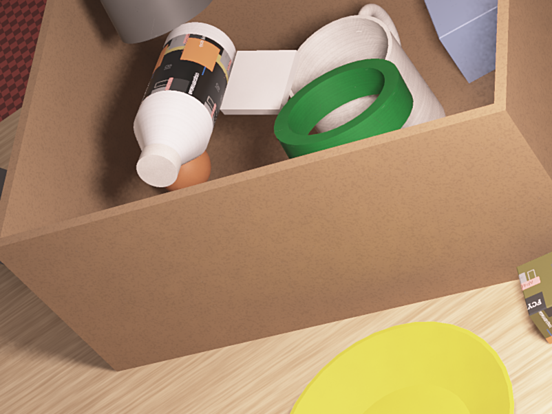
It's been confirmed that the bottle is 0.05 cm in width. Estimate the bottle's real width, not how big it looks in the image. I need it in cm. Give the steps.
0.05 cm can't be right, so I'll go by the picture.
Distance: about 140.2 cm
Edges: (145, 92), (216, 117)
Span in pixels = sqrt((216 - 145)^2 + (117 - 92)^2) = 75 px
Focal length: about 1910 px
Real span = distance * span in pixels / focal length = 140.2 * 75 / 1910 = 5.5 cm
